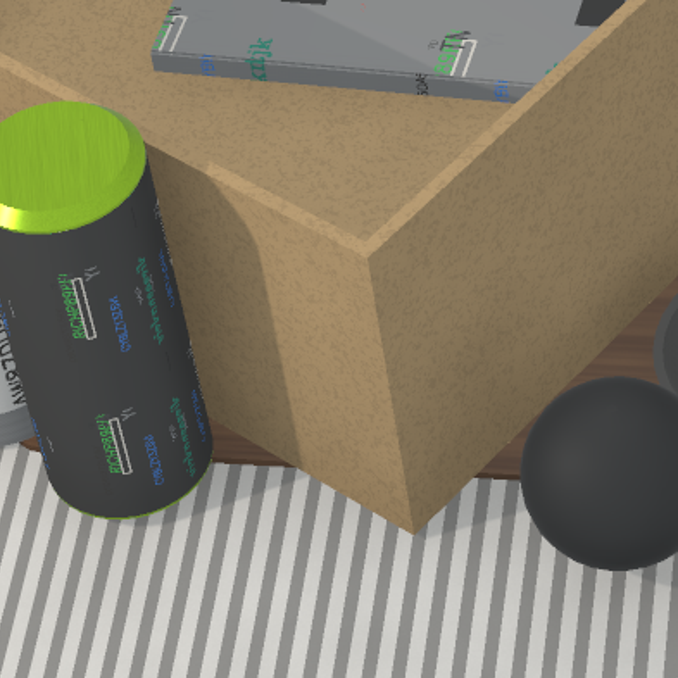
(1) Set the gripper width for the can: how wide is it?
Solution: ~5.2 cm
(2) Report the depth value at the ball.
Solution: ~91.9 cm
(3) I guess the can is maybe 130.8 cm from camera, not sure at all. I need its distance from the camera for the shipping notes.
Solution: ~93.2 cm
